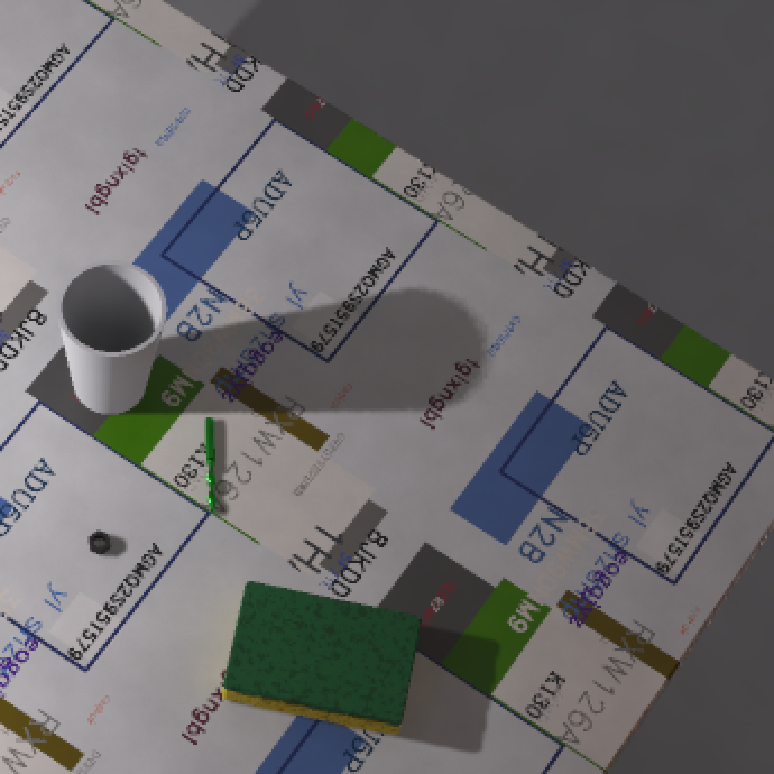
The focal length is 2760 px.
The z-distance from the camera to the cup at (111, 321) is 178 cm.
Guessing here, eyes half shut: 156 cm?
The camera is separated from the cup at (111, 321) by 178 cm.
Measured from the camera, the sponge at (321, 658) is 171 cm away.
